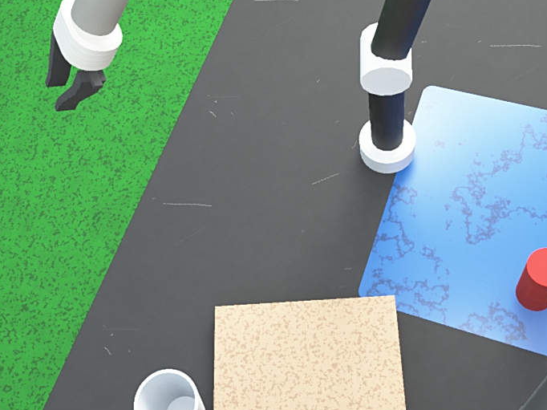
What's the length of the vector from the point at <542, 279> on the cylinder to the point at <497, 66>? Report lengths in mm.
333 millimeters
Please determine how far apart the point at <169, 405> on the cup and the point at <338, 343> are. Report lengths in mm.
203 millimeters
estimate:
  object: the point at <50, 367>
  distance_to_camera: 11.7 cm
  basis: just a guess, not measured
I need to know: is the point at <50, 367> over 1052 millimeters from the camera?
Yep
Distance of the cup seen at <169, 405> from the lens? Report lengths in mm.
869 millimeters
